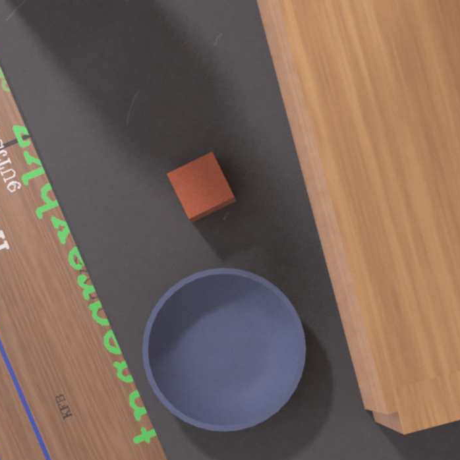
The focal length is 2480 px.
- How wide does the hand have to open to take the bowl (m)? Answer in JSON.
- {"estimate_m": 0.09}
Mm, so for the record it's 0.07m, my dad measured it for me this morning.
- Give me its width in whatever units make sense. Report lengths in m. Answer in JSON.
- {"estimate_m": 0.07}
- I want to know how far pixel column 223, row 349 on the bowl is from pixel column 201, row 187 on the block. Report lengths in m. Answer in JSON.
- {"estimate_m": 0.07}
